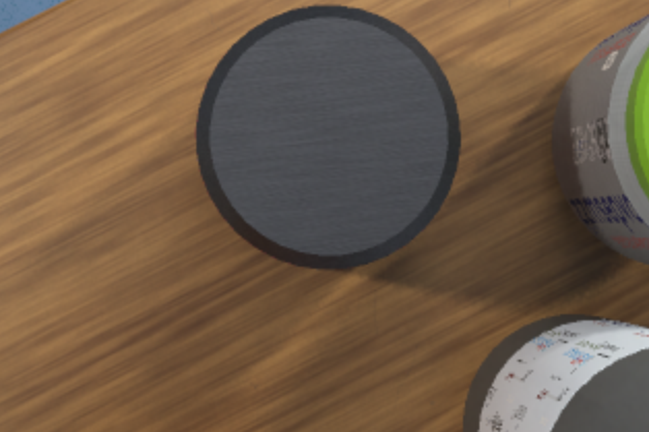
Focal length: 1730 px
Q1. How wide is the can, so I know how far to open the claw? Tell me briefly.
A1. Around 73 mm across.

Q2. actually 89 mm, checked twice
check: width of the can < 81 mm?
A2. No.

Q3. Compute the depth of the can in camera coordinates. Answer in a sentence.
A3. It's 585 mm away.

